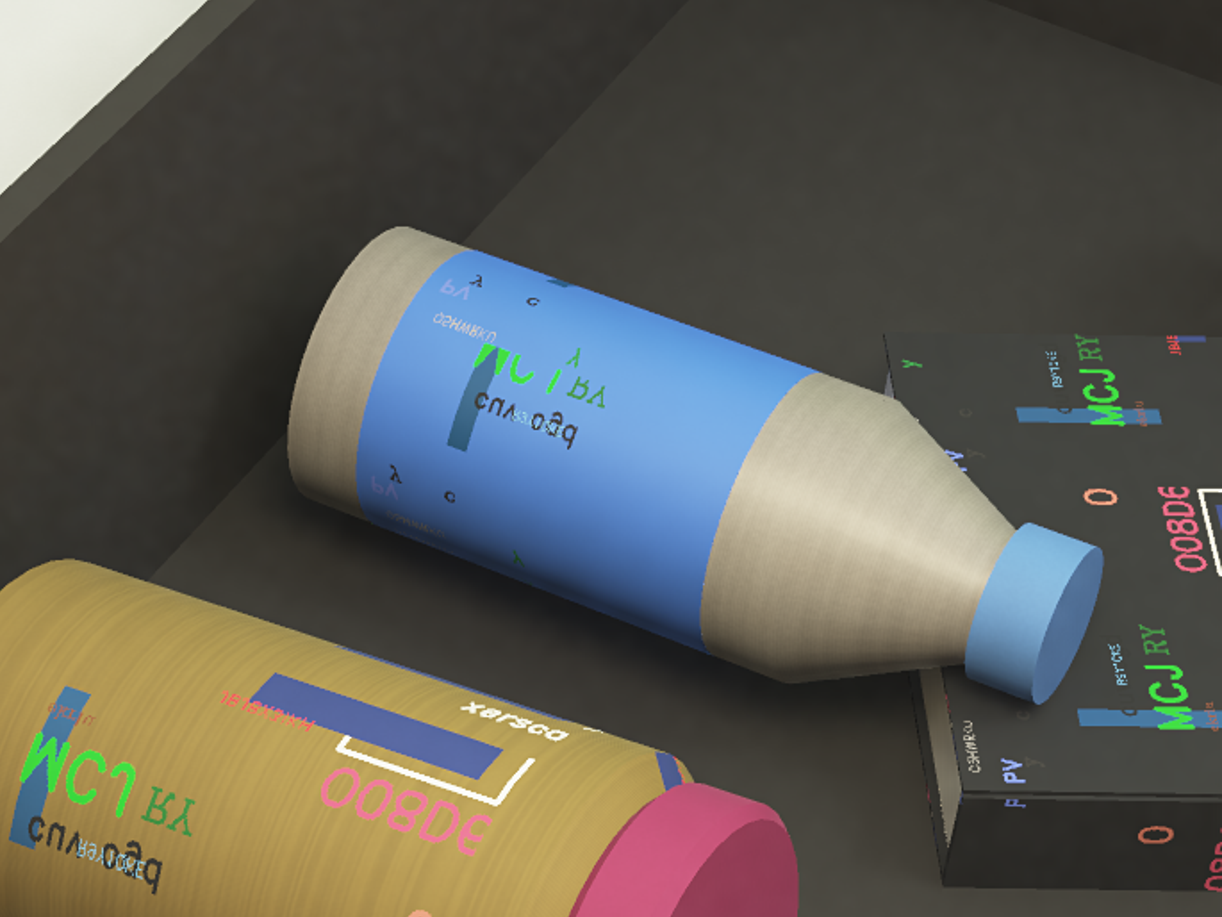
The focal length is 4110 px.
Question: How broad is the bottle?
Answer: 5.4 cm

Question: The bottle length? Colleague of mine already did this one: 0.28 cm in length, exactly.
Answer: It looks closer to 15.1 cm, so I'd double-check that 0.28 cm.

